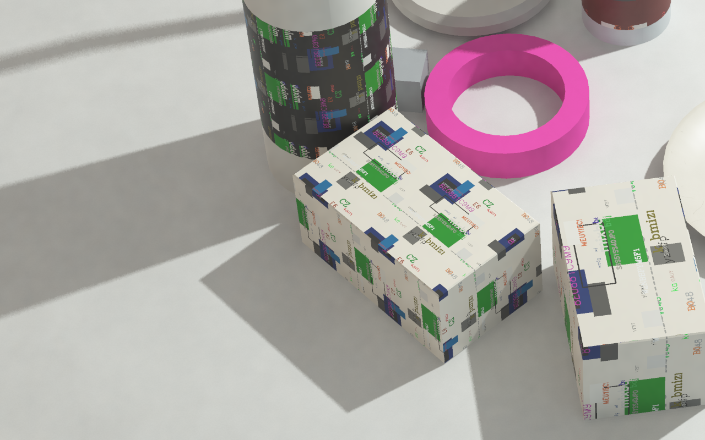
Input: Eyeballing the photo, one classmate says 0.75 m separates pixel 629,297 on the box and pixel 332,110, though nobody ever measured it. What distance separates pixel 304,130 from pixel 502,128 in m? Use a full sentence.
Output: A string stretched from pixel 304,130 to pixel 502,128 would measure 0.15 m.
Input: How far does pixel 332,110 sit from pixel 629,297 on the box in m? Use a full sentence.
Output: The segment joining pixel 629,297 on the box and pixel 332,110 has a length of 0.23 m.
